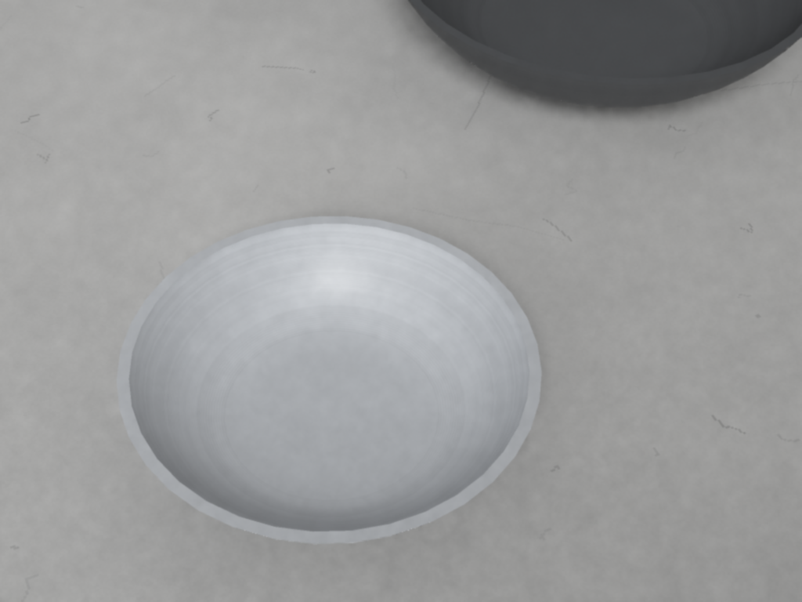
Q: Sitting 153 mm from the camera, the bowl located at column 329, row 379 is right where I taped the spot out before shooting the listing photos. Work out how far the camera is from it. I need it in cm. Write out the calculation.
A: Depth = 15.3 cm (from the question)
So the depth is 15.3 cm.
